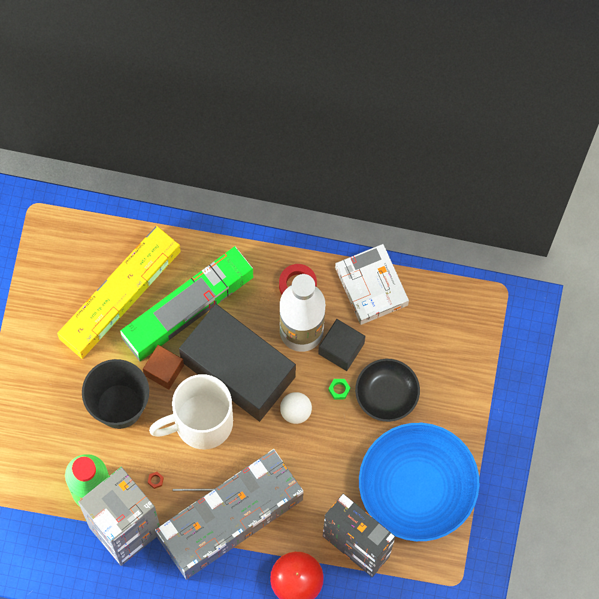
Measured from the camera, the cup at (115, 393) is 3.3 m away.
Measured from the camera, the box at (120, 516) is 3 m away.
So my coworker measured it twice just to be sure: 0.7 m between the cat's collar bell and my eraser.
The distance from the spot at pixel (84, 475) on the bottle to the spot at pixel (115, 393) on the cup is 0.2 m.
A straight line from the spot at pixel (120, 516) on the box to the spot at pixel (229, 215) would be 1.1 m long.
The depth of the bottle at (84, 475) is 3.1 m.
